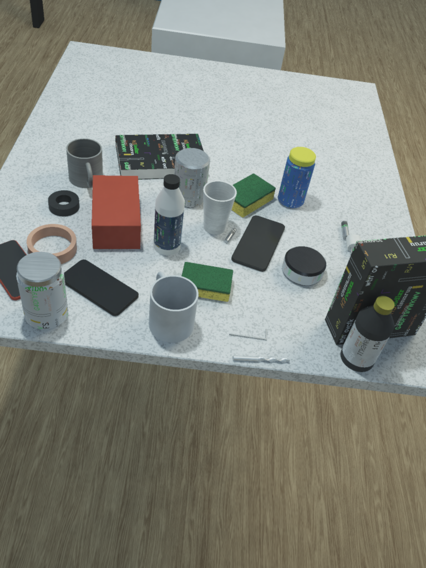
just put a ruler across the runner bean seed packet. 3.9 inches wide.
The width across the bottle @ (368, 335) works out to 2.4 inches.
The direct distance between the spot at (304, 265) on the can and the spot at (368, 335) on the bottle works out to 9.3 inches.
